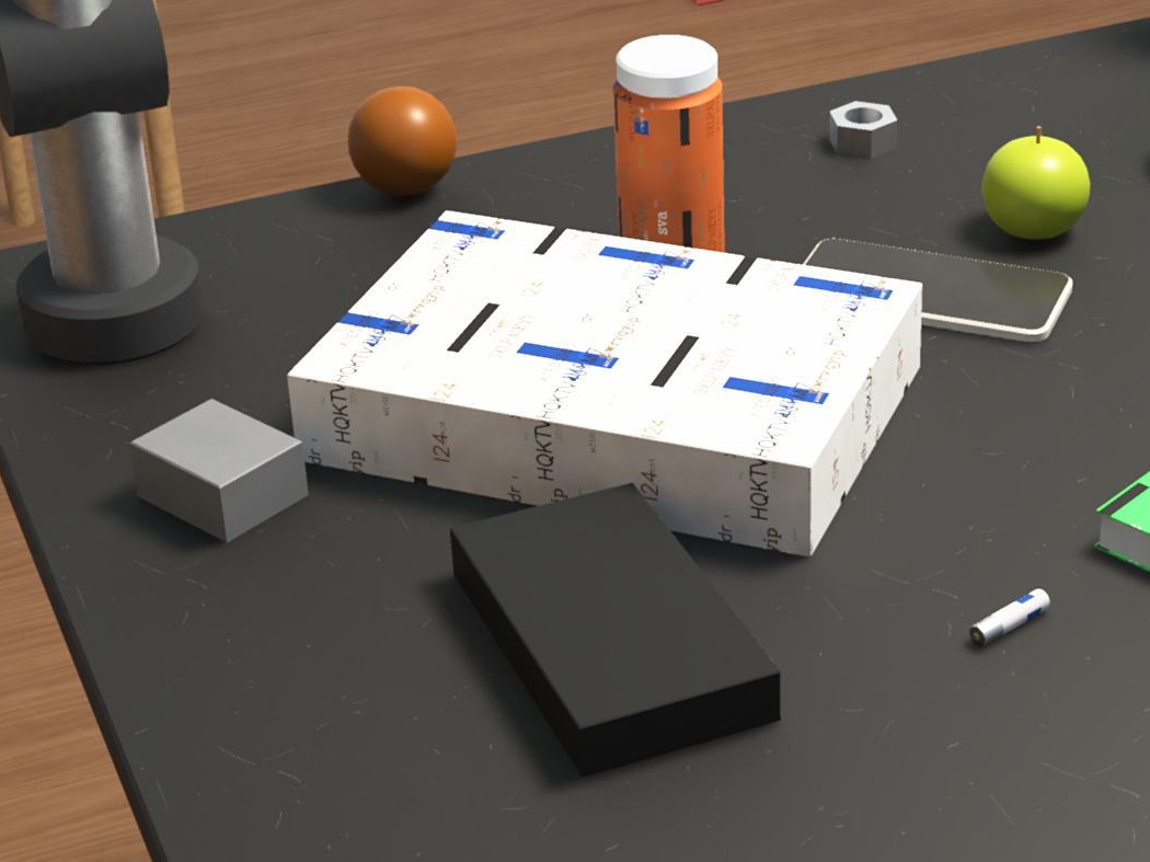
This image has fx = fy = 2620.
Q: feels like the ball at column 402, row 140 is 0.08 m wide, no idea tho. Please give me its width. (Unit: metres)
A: roughly 0.07 m
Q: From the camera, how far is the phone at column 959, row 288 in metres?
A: roughly 1.48 m
